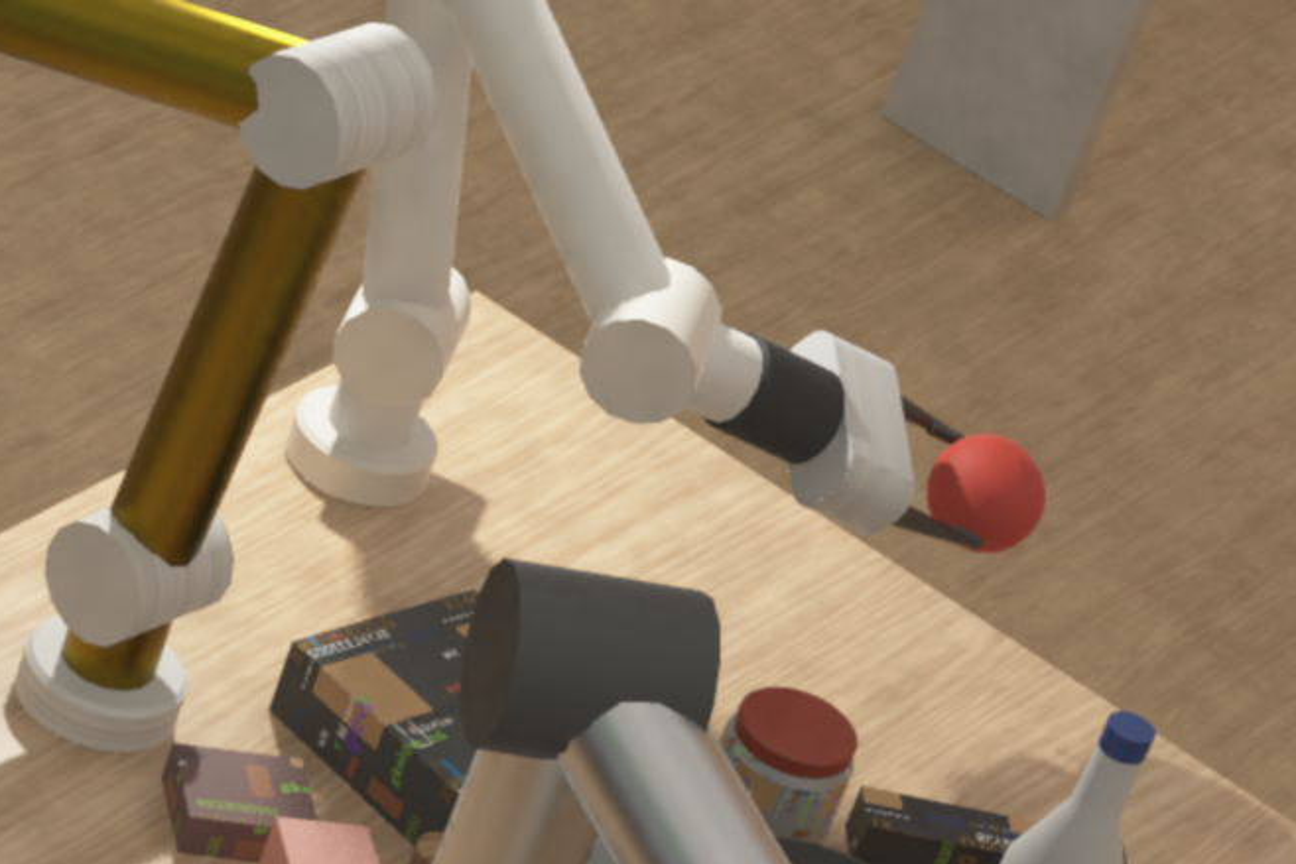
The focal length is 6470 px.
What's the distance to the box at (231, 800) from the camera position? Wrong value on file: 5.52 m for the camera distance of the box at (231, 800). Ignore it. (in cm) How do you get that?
Physical size ≈ 9.5 cm
Opposite edges: (165, 796), (316, 815)
Size in the image = sqrt((316 - 165)^2 + (815 - 796)^2) = 152 px
Depth = focal length * physical size / size in the image = 6470 * 9.5 / 152 = 404.4 cm
